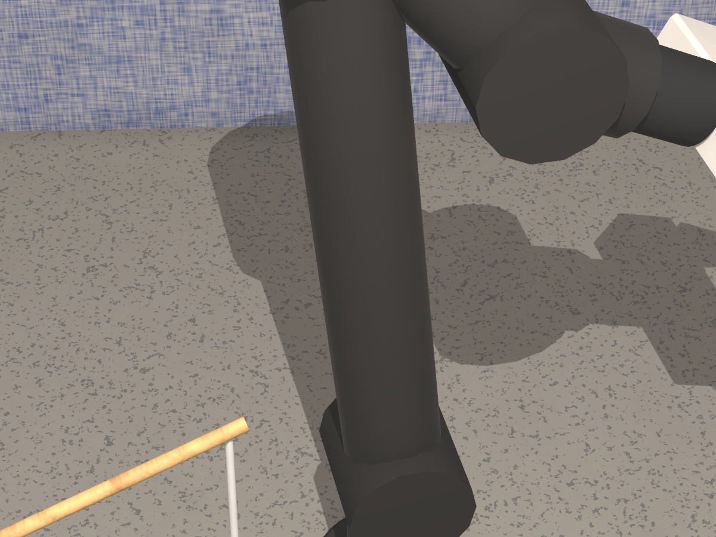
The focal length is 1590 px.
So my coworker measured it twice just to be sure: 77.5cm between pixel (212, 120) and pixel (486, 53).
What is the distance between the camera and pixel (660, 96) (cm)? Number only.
84.6
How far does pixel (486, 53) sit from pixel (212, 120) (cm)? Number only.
77.5
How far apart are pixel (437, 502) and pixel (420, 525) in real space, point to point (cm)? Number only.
2.1
